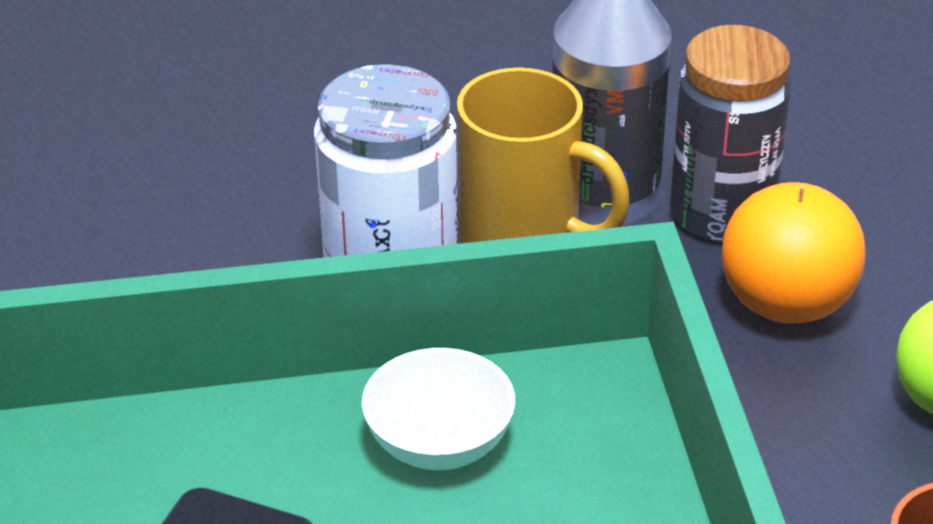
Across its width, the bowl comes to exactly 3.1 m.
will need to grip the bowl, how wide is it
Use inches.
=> Roughly 3.1 inches. The 3.1 m figure must have the wrong number or unit.
